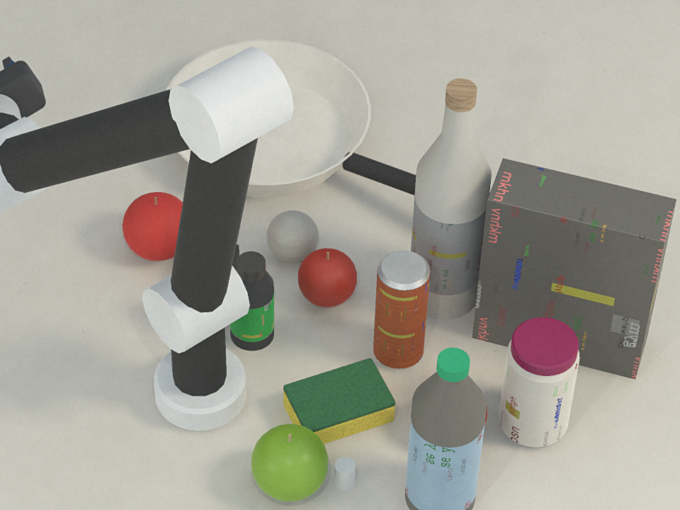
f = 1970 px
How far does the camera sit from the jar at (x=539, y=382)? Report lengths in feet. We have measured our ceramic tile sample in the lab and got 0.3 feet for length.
Around 6.3 feet.
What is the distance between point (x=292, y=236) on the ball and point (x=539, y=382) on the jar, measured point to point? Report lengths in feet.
Around 1.1 feet.
